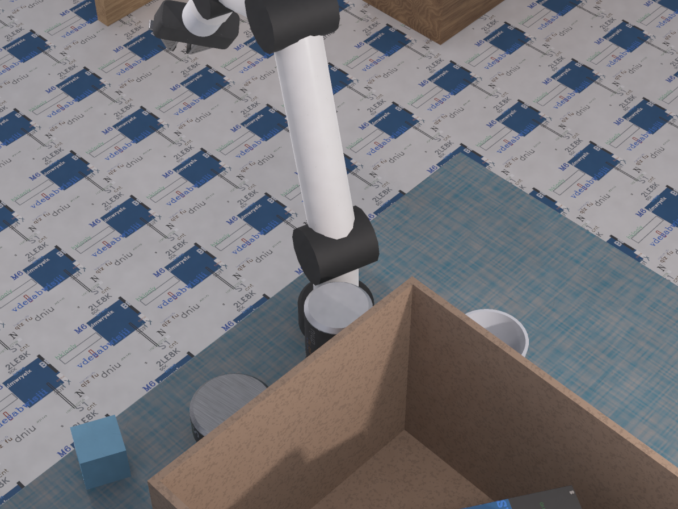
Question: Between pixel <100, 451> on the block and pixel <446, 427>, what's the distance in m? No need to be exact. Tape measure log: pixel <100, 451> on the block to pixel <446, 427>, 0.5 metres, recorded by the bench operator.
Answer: 0.5 metres

